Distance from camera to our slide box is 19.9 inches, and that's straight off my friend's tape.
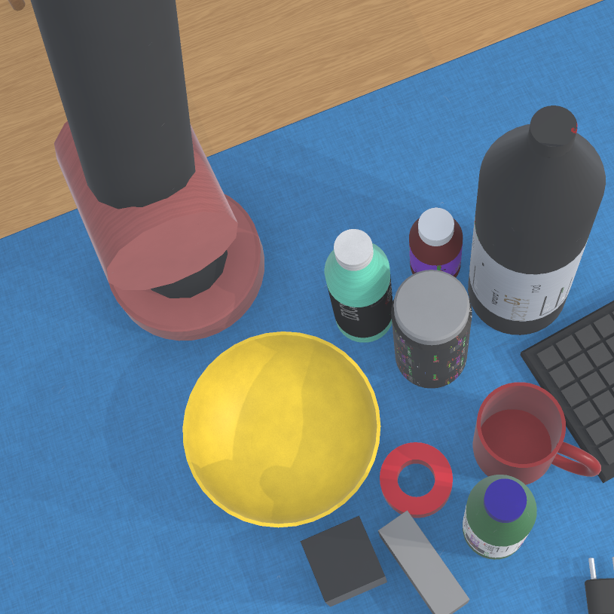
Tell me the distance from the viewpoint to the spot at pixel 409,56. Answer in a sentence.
Relative to the camera, the spot at pixel 409,56 sits at a depth of 85.3 inches.
